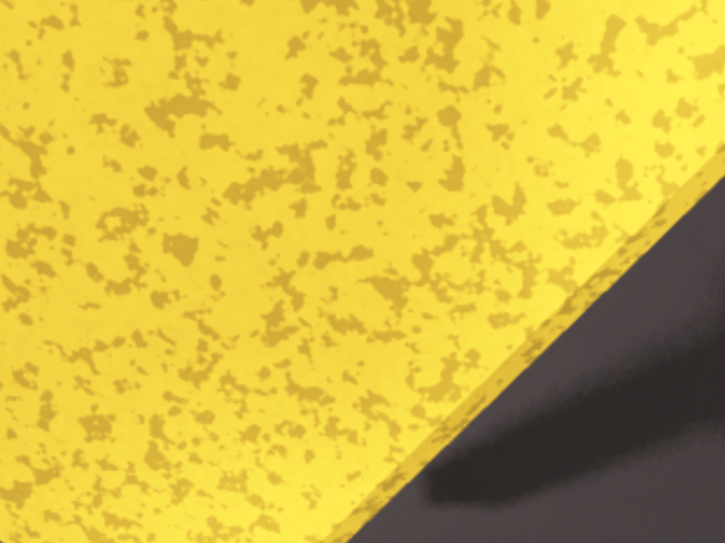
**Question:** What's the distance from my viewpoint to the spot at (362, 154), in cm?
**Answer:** 6.7 cm

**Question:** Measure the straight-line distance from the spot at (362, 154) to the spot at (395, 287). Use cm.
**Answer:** 0.8 cm

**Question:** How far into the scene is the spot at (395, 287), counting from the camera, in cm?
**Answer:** 7.1 cm

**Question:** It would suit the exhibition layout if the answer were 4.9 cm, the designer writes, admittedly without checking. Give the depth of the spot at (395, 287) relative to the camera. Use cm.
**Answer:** 7.1 cm

